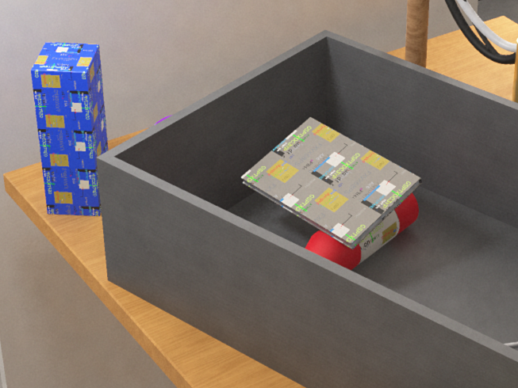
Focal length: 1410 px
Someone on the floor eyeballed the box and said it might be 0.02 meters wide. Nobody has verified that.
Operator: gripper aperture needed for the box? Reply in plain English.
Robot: That'd be about 0.08 meters.
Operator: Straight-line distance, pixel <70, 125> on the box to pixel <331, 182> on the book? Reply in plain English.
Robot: Around 0.32 meters.
